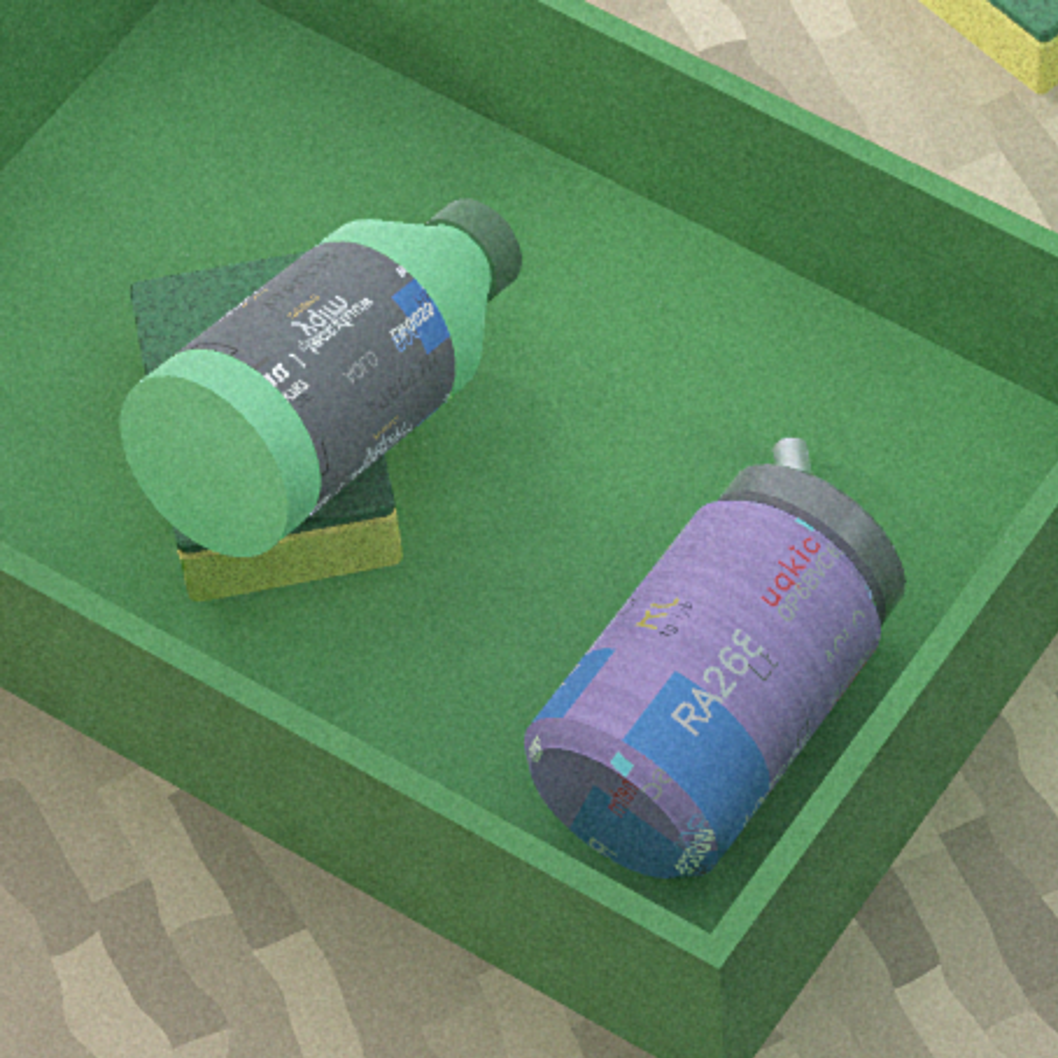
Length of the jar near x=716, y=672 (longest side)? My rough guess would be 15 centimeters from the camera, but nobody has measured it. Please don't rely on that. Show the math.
Depth ≈ 125.7 cm
Edge pixels: (585, 842), (851, 500)
Span in the image = √((851 - 585)² + (842 - 500)²) = 433 px
Focal length ≈ 4400 px
True span = depth × span in the image / focal length = 125.7 × 433 / 4400 = 12.4 cm
